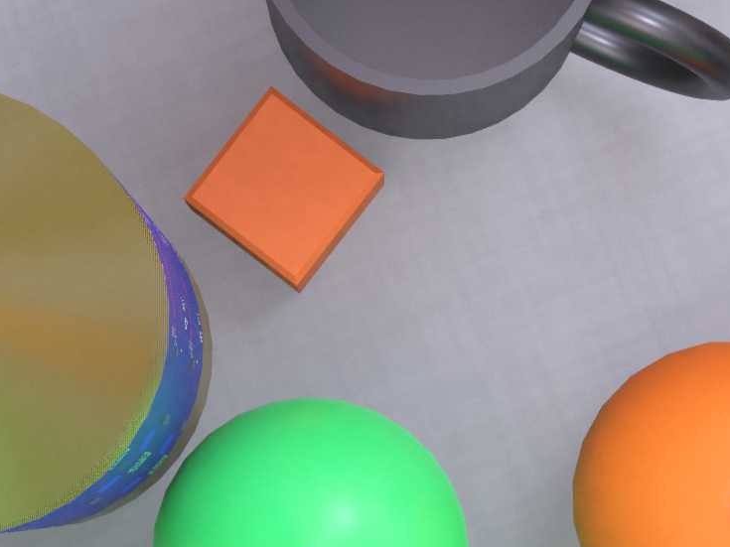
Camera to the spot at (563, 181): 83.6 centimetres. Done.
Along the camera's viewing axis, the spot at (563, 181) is 83.6 centimetres out.
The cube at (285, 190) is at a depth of 80.2 centimetres.
